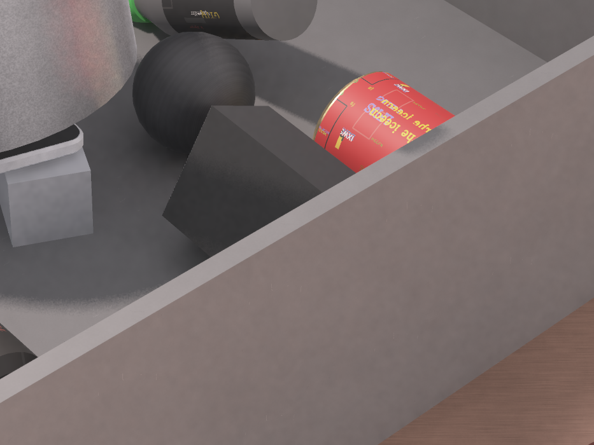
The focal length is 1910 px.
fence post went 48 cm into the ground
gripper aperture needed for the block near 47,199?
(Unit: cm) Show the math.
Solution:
Depth ~ 98.2 cm
Edges: (3, 214), (91, 189)
Size in pixels = sqrt((91 - 3)**2 + (214 - 189)**2) = 91 px
Actual size = depth * size in pixels / focal length = 98.2 * 91 / 1910 = 4.7 cm
